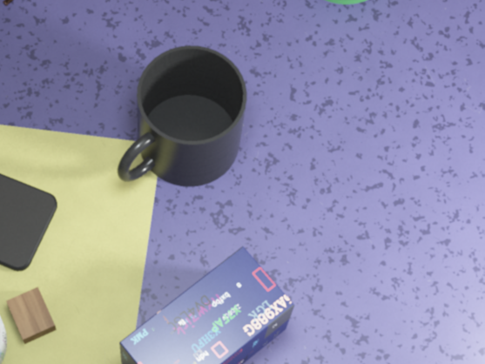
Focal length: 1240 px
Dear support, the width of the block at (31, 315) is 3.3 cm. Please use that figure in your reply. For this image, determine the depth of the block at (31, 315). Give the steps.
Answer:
Physical size = 3.3 cm (from the question)
Opposite edges: (15, 322), (46, 308)
Size in the image = √((46 − 15)² + (322 − 308)²) = 34 px
Depth = focal length × physical size ÷ size in the image = 1240 × 3.3 ÷ 34 = 120.4 cm
